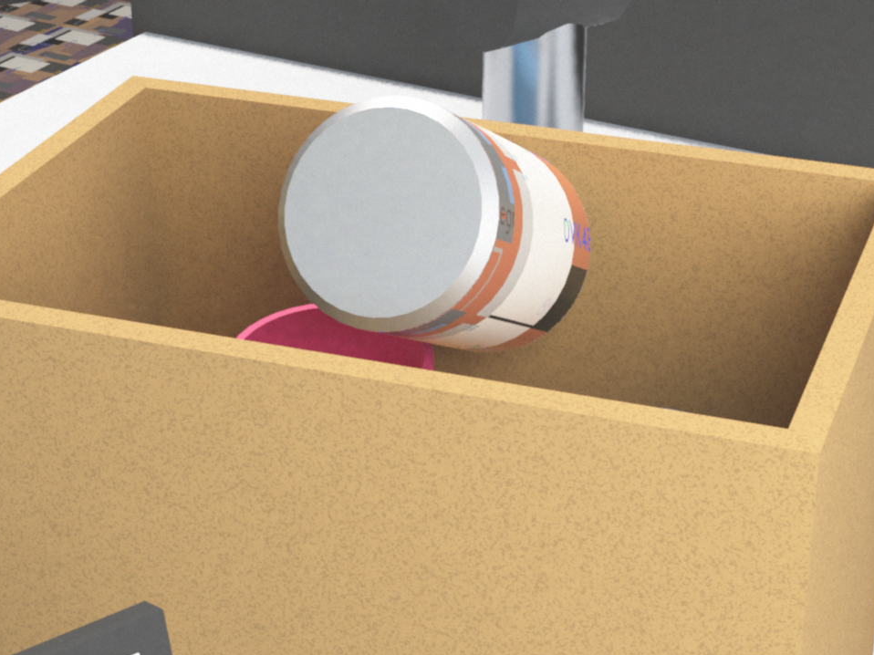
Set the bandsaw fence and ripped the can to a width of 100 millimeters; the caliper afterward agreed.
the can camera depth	935 millimeters.
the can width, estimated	100 millimeters.
